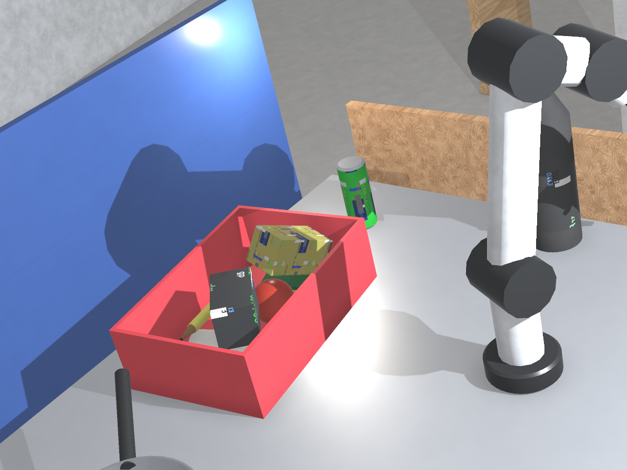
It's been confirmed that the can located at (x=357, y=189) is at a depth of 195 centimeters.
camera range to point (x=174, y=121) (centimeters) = 201
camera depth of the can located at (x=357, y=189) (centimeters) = 195
